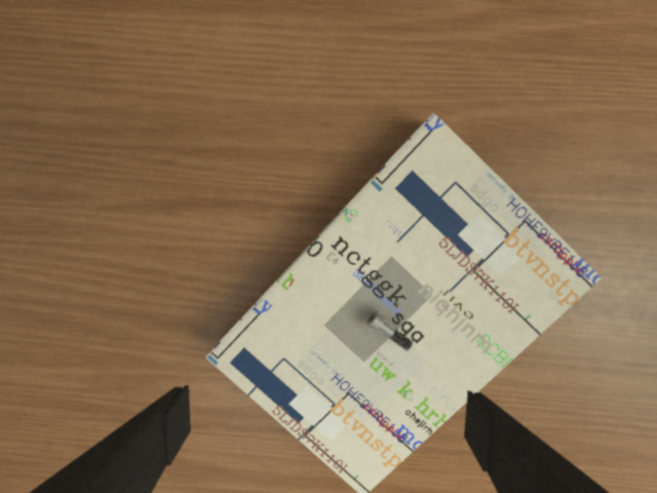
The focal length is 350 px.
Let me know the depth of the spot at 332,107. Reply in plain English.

The range from the camera to the spot at 332,107 is 0.242 meters.

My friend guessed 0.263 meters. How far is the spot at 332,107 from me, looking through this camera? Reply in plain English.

The camera sees the spot at 332,107 at a depth of 0.242 meters.

